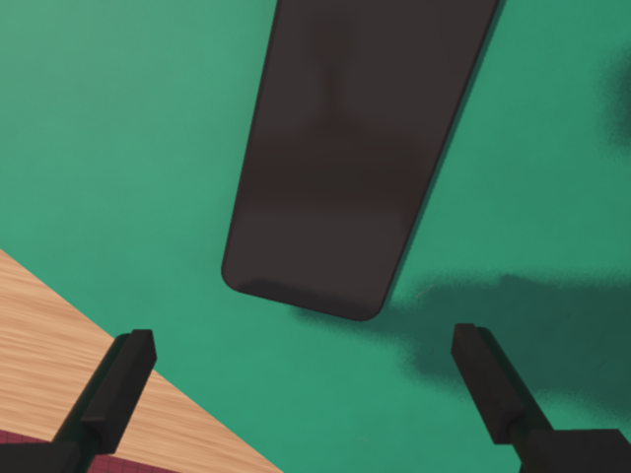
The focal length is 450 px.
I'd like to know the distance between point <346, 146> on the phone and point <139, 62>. about 0.083 meters
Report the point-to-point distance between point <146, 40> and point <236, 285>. about 0.101 meters
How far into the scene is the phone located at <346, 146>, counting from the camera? about 0.17 meters
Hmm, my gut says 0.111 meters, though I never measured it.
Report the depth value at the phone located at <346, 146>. about 0.17 meters
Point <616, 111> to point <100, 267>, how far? about 0.221 meters
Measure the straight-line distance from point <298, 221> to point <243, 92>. about 0.054 meters
